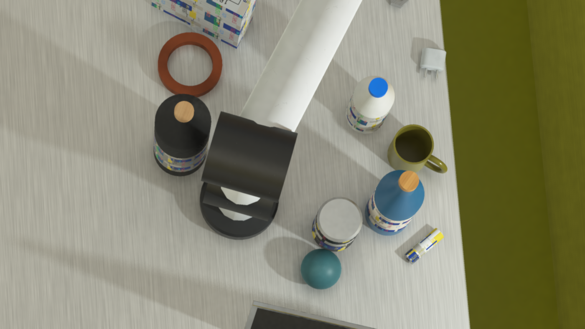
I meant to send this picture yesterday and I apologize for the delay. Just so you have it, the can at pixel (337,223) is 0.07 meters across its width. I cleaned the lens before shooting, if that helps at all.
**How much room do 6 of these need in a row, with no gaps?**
0.42 meters

